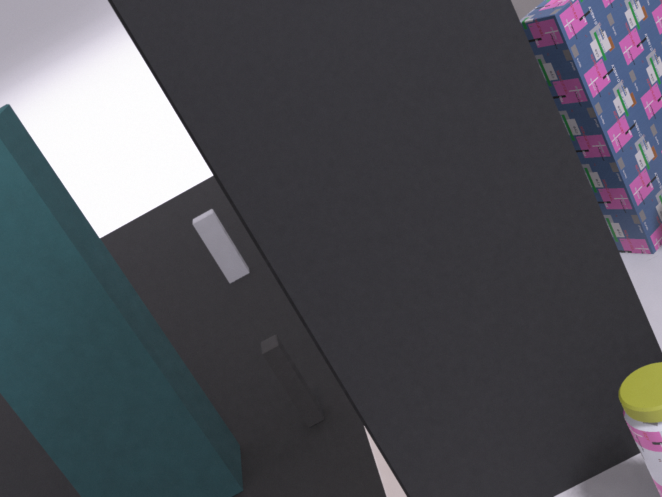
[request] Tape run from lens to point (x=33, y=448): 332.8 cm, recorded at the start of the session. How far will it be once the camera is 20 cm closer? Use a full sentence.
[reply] That comes to 312.8 cm.
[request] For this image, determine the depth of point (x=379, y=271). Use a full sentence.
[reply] The distance from the camera to point (x=379, y=271) is 73.7 cm.
